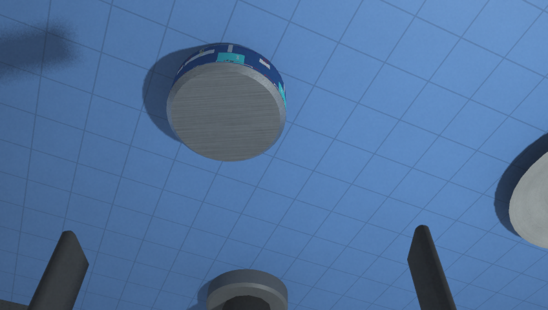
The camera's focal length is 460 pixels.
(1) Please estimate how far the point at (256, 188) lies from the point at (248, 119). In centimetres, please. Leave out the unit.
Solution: 10
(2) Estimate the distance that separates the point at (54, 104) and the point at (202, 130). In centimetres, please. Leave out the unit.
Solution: 13
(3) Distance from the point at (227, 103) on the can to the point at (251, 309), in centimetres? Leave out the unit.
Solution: 25
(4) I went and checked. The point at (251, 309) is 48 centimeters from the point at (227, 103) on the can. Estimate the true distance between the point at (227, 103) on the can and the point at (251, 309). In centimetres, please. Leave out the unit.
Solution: 48
